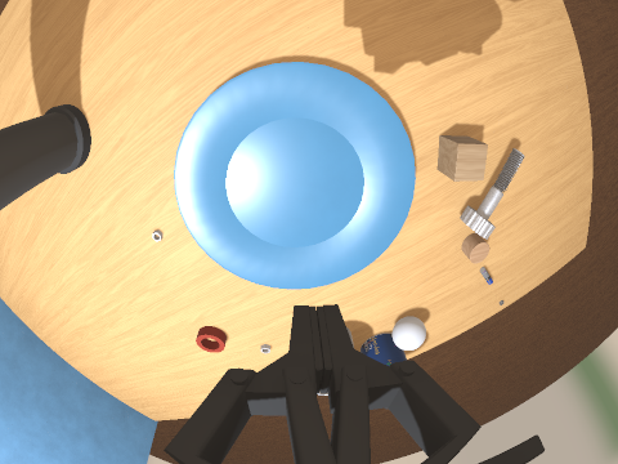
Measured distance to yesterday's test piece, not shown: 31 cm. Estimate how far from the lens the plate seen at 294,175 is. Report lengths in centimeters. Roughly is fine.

29 cm

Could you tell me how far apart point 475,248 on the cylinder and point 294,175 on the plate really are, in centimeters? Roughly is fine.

26 cm

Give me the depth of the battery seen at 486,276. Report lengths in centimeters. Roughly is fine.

39 cm

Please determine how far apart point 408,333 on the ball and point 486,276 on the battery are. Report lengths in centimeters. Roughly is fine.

16 cm

